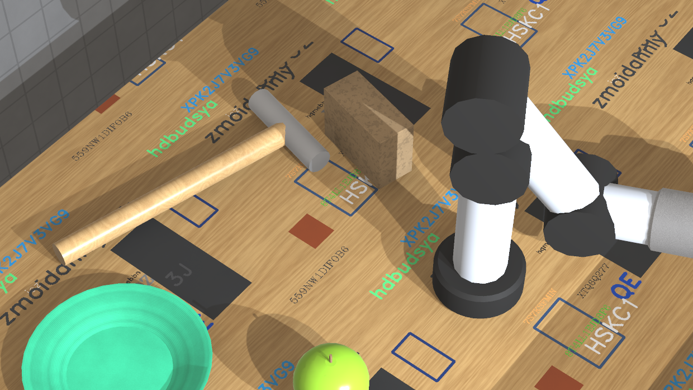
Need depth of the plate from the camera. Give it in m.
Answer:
1.35m, roughly.
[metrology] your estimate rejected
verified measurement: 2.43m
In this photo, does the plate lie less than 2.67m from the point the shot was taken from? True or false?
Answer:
True.
